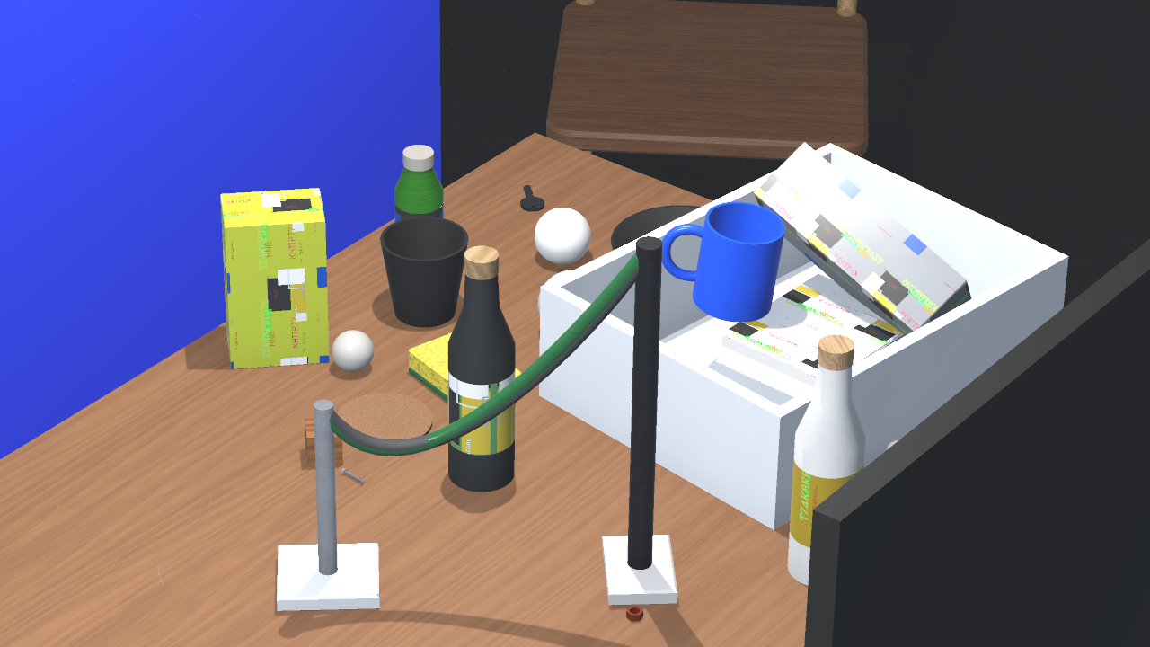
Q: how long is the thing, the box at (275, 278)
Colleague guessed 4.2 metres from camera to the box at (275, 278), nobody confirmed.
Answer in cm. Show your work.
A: Distance ≈ 324.9 cm
Edge pixels: (272, 191), (280, 365)
Apparent span = √((280 − 272)² + (365 − 191)²) = 174 px
Focal length ≈ 3440 px
Real span = distance × apparent span / focal length = 324.9 × 174 / 3440 = 16.4 cm
